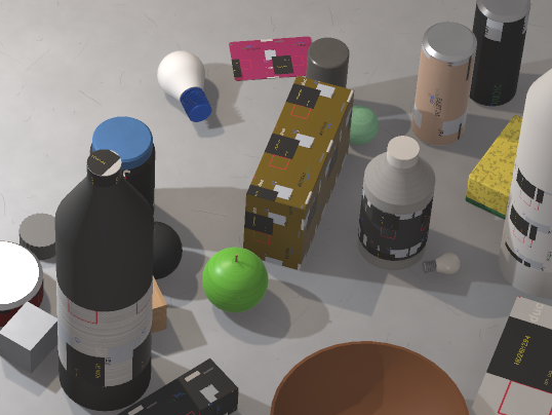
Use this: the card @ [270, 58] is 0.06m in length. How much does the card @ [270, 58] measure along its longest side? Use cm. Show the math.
Physical size = 6.0 cm (from the question)
So the length is 6.0 cm.
